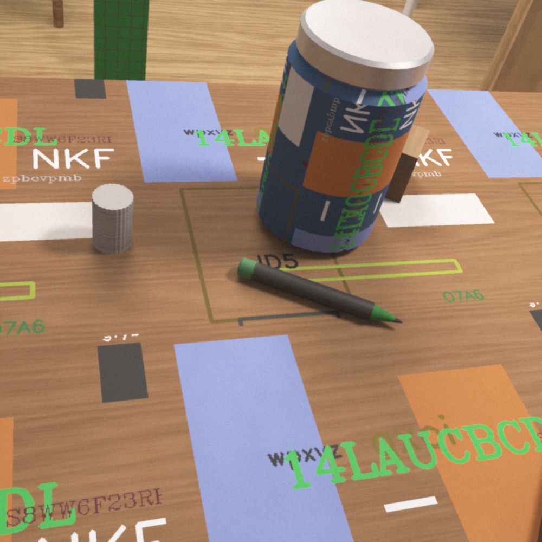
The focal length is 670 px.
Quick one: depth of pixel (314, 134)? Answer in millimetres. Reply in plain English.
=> I'd estimate 334 mm.
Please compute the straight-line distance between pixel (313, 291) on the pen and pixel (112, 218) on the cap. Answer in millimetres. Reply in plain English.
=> About 112 mm, straight-line.
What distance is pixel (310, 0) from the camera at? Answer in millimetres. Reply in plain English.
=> That's 2239 mm.
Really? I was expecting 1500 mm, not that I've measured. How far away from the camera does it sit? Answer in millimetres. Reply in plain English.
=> It's 2239 mm away.
